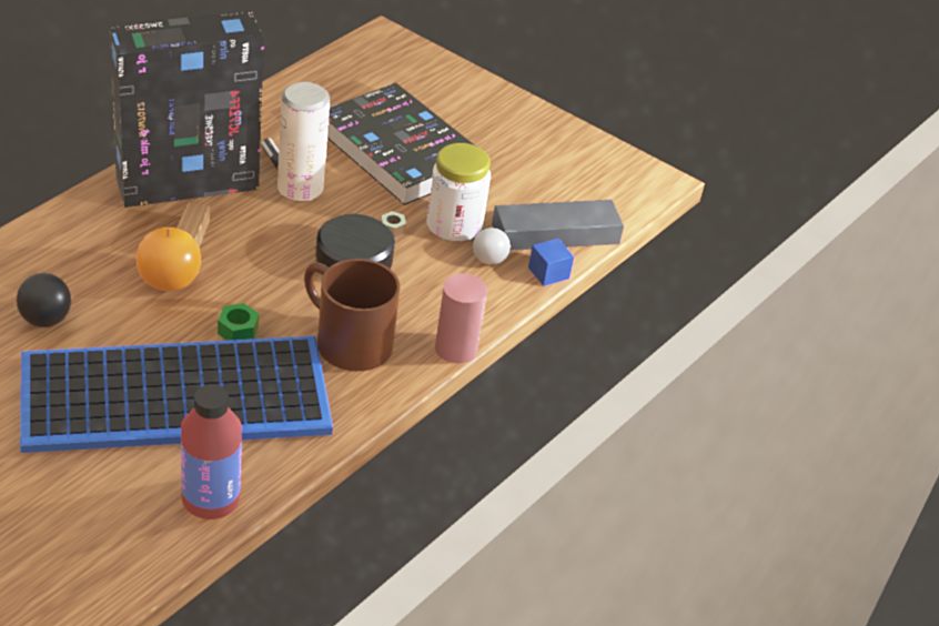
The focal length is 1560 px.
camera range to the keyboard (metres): 1.54
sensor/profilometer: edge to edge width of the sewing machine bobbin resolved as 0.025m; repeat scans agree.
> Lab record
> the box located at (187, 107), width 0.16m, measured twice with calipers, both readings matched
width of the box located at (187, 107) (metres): 0.16
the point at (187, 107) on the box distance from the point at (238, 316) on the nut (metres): 0.24
